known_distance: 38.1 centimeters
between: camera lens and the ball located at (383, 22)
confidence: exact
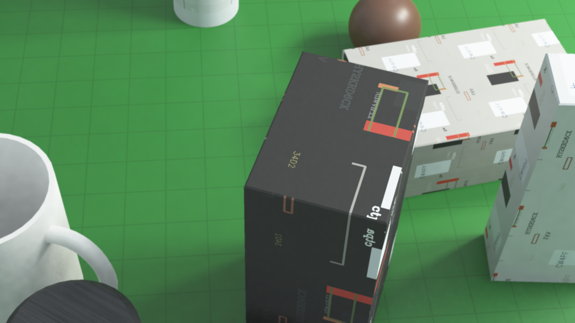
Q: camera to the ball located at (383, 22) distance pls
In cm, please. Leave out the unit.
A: 38.1
